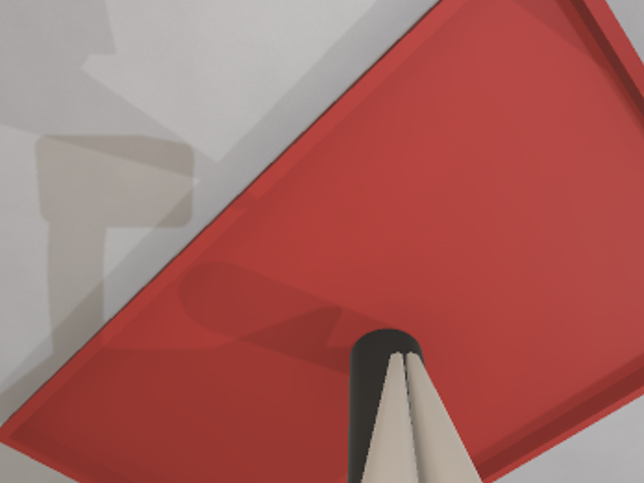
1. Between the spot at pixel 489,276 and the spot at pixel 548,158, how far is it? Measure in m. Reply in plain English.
As the crow flies, the spot at pixel 548,158 to the spot at pixel 489,276 is 0.051 metres.
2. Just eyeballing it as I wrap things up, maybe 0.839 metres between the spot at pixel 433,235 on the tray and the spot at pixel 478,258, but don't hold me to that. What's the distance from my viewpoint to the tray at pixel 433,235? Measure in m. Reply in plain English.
Measured from the camera, the tray at pixel 433,235 is 0.159 metres away.
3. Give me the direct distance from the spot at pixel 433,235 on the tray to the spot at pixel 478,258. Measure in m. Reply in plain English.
A string stretched from the spot at pixel 433,235 on the tray to the spot at pixel 478,258 would measure 0.021 metres.
